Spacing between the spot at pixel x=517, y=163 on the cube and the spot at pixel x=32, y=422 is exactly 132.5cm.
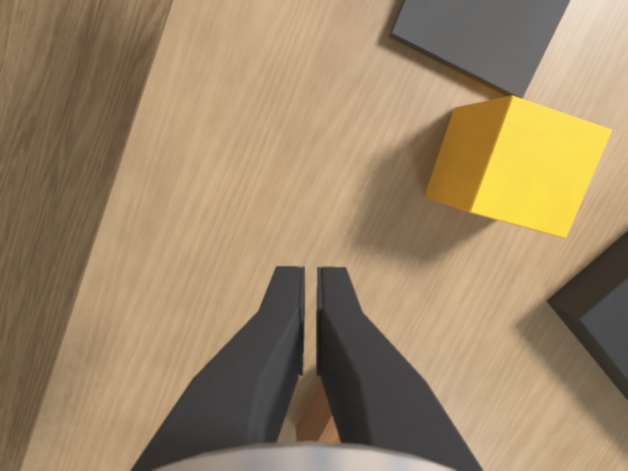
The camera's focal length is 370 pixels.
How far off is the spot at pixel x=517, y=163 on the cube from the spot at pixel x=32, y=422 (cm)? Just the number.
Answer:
132.5
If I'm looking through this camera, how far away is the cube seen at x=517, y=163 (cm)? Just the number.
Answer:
16.6
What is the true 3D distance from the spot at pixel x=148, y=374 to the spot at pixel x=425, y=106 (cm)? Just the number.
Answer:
23
